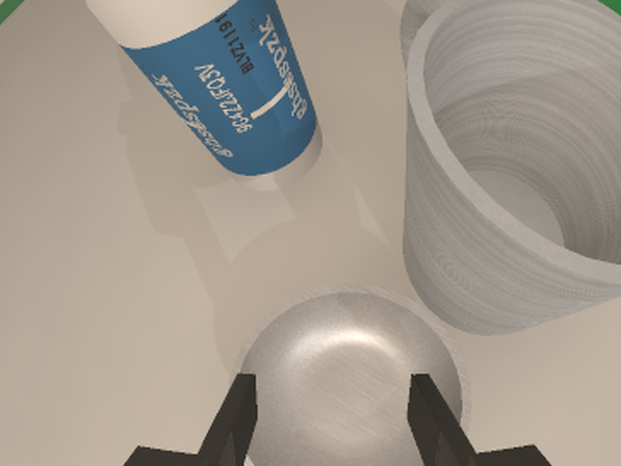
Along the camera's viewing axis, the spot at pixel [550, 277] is 0.051 m out.
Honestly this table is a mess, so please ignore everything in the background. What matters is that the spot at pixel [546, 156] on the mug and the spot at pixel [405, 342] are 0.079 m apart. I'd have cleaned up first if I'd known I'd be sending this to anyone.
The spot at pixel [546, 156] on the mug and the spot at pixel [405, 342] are 0.079 m apart.
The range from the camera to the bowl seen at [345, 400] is 0.118 m.
